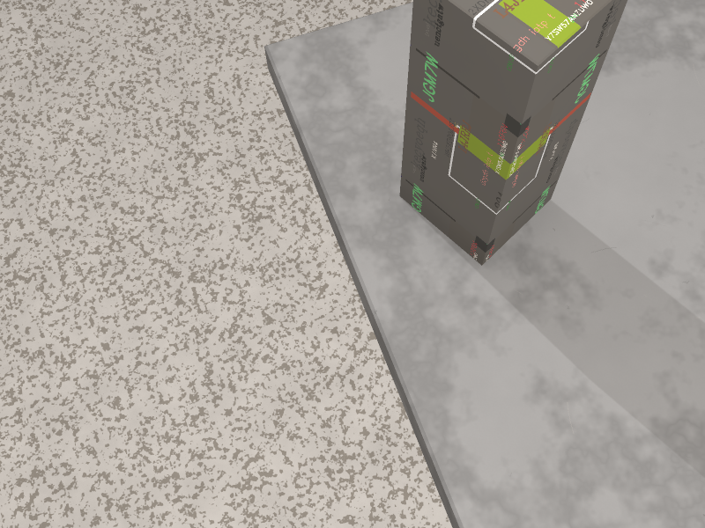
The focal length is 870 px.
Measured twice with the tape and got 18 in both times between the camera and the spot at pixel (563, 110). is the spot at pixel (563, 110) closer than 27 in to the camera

Yes.

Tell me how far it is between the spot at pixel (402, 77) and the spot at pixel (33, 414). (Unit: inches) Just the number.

37.1

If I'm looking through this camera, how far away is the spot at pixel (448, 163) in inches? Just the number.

19.7

